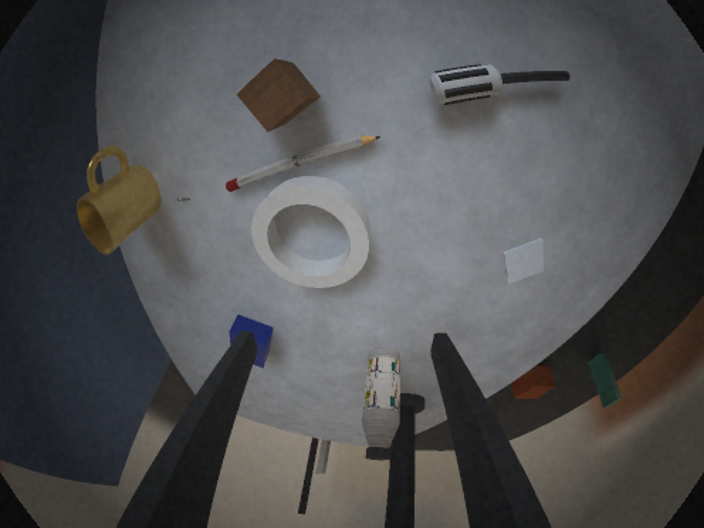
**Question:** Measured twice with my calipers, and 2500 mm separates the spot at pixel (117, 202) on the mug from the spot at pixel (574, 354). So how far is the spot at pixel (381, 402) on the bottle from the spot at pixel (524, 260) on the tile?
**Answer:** 221 mm

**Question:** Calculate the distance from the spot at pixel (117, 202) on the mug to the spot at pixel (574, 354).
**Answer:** 2500 mm

